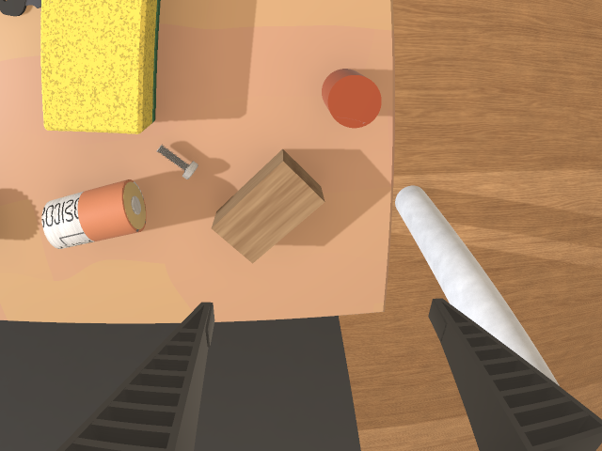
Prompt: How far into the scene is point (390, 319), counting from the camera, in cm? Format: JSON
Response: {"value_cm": 129.7}

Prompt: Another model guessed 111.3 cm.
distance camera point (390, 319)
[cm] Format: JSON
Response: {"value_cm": 129.7}

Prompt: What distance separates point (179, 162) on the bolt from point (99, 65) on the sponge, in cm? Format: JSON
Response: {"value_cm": 7.5}

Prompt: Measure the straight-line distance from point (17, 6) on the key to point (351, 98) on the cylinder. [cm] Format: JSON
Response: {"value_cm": 20.8}

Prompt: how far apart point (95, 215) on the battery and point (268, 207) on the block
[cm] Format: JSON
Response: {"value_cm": 10.2}

